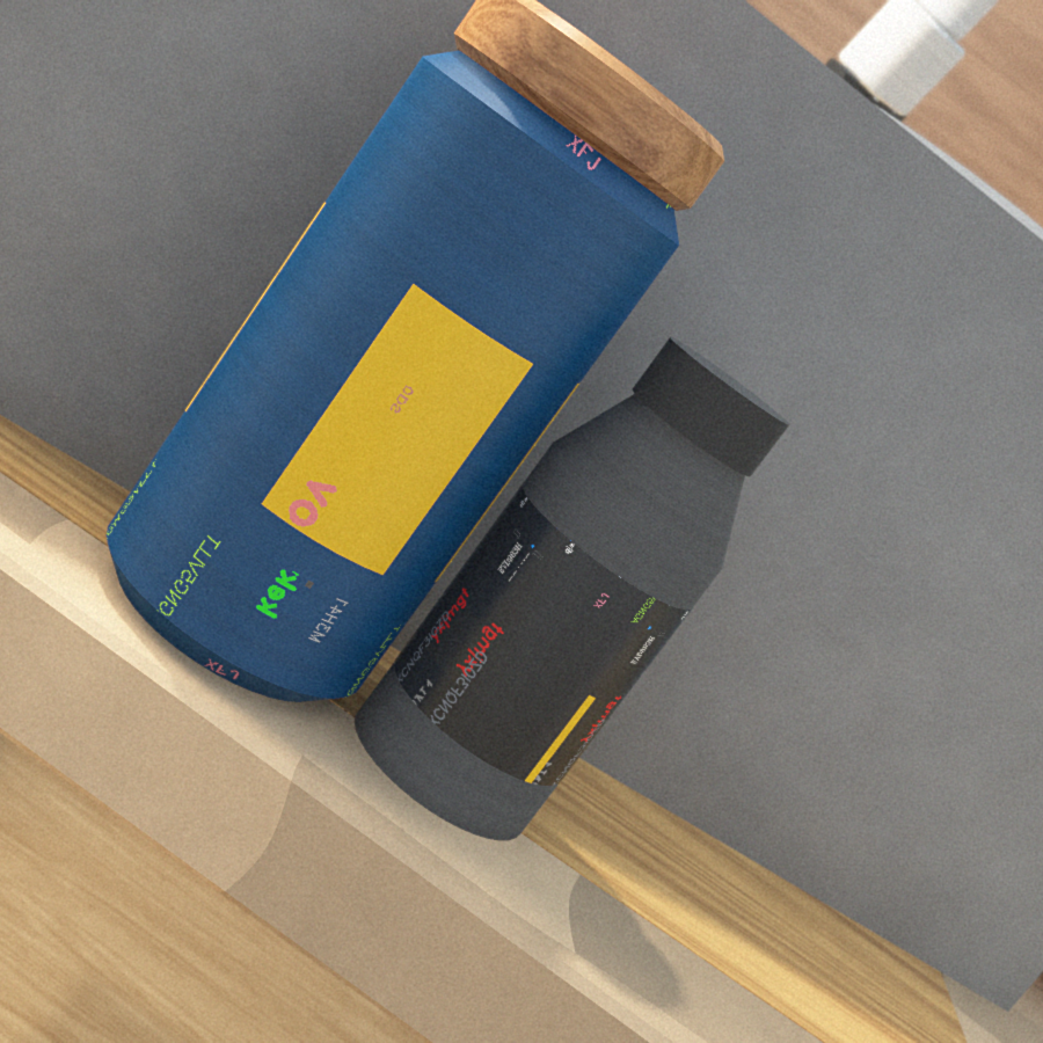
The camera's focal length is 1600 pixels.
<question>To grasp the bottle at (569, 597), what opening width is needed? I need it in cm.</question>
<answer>4.2</answer>
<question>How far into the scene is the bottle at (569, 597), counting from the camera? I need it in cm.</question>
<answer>31.1</answer>
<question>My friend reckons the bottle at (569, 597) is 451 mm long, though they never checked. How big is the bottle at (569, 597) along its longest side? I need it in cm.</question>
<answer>10.5</answer>
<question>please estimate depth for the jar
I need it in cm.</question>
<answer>29.2</answer>
